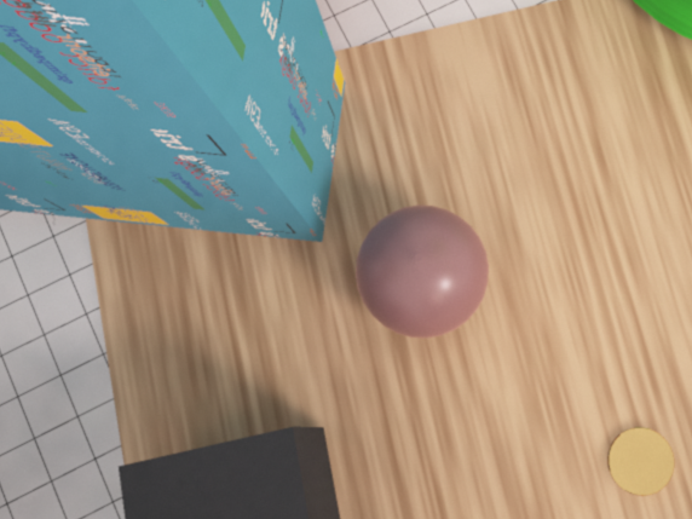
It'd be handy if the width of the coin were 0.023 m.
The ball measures 0.038 m across.
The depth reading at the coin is 0.246 m.
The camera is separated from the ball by 0.22 m.
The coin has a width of 0.02 m.
